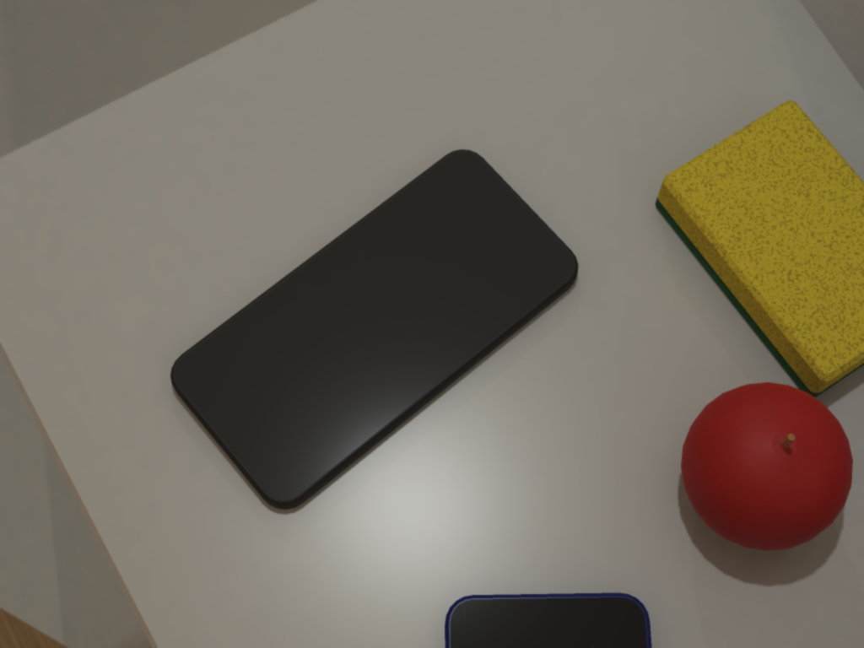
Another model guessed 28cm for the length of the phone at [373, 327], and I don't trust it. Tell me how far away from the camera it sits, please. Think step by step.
Actual span ≈ 15.8 cm
Edge pixels: (220, 446), (524, 201)
Span in the image = √((524 − 220)² + (446 − 201)²) = 390 px
Focal length ≈ 1420 px
Depth = focal length × actual span ÷ span in the image = 1420 × 15.8 ÷ 390 = 57.5 cm
